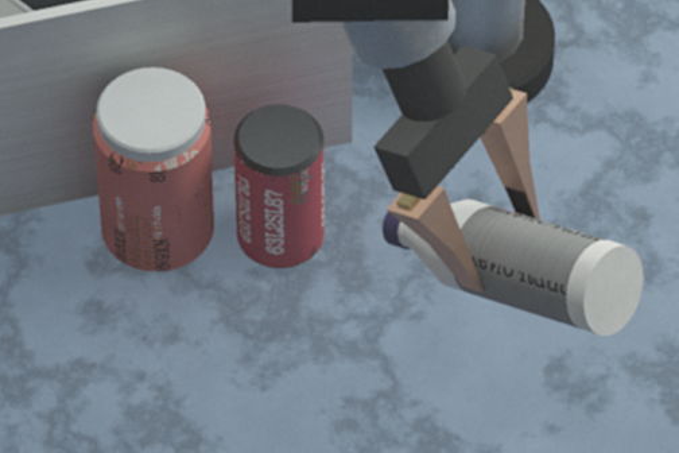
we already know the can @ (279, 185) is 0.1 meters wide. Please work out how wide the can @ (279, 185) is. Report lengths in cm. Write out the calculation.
Actual size ≈ 10.0 cm (as stated)
So the width is 10.0 cm.
